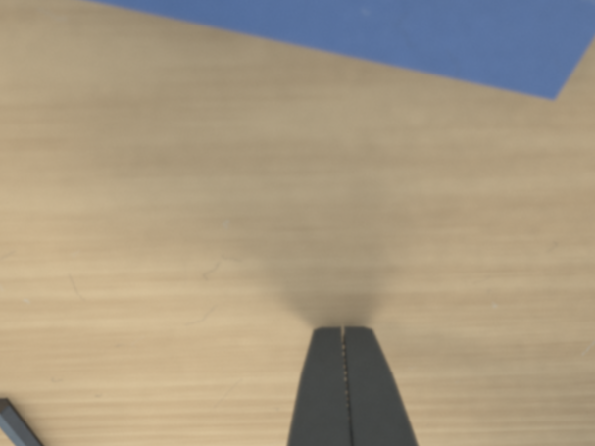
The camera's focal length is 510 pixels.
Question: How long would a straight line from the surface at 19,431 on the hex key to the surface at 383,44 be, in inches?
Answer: About 6.4 inches.

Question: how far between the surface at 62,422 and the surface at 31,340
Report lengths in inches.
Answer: Straight line: 1.9 inches.

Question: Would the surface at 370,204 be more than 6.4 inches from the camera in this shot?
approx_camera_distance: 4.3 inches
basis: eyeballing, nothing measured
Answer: nope

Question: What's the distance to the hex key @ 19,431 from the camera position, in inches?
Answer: Approximately 6.5 inches.

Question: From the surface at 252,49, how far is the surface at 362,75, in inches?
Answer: They're about 0.8 inches apart.

